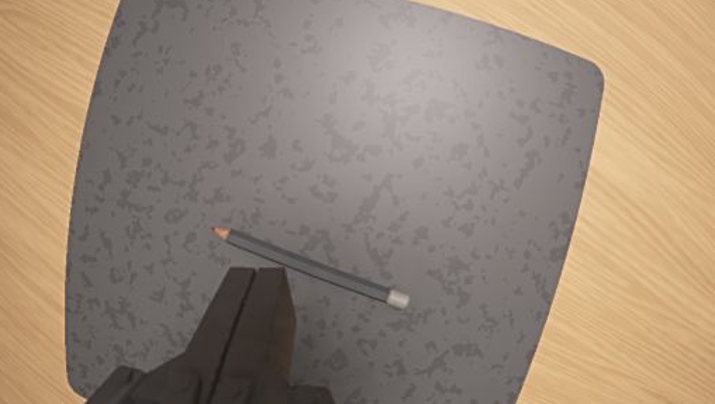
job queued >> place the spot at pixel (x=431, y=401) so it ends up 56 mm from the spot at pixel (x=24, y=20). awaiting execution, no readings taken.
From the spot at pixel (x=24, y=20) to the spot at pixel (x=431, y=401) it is 371 mm.
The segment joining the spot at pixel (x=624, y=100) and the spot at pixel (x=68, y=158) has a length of 335 mm.
